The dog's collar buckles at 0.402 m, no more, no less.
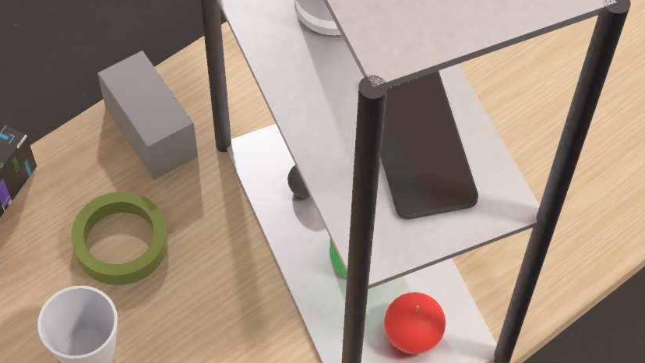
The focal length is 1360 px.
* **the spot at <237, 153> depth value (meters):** 1.529
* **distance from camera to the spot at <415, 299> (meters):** 1.38
